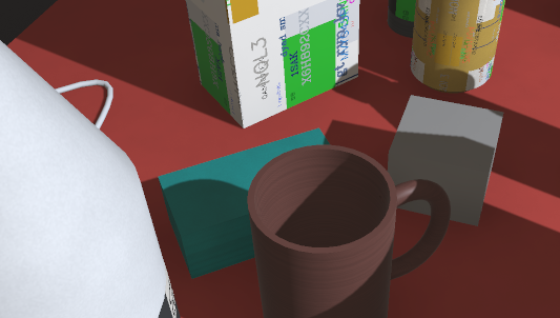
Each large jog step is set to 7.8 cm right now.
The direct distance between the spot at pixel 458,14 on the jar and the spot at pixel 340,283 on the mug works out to 23.5 cm.
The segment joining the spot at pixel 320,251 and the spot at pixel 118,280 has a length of 12.3 cm.
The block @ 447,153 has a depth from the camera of 39.8 cm.
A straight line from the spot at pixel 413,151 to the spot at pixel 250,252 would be 11.1 cm long.
